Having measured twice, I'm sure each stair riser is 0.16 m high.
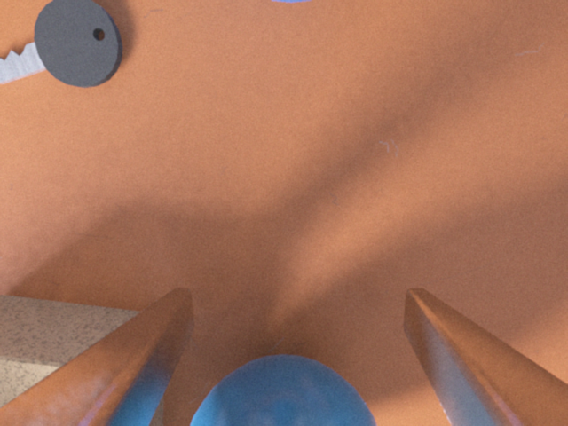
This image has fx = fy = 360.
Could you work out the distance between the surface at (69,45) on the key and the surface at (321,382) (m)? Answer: 0.136 m.
